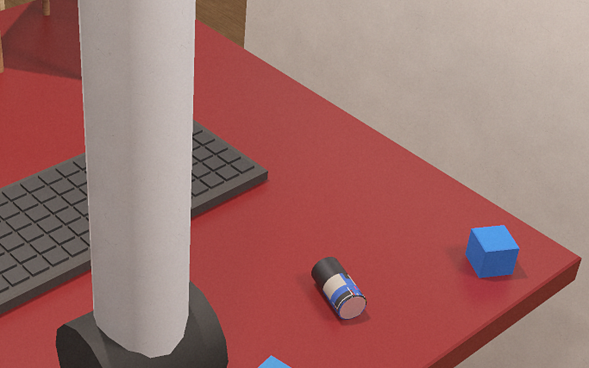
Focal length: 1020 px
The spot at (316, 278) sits 85 cm from the camera.
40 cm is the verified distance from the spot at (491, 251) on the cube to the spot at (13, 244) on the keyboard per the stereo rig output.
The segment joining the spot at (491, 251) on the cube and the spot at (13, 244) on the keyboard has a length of 40 cm.
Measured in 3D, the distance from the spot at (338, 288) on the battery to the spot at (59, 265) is 23 cm.
